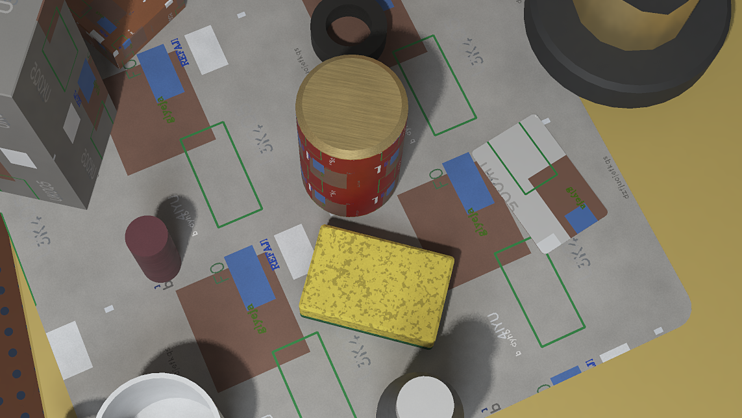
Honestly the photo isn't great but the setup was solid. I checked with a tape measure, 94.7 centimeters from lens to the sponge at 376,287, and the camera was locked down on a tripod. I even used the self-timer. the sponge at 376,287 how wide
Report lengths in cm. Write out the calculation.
Depth = 94.7 cm (your figure)
Endpoints: (364, 333), (387, 240)
Apparent size = sqrt((387 - 364)**2 + (333 - 240)**2) = 96 px
Focal length ~ 1210 px
Real size = depth * apparent size / focal length = 94.7 * 96 / 1210 = 7.5 cm
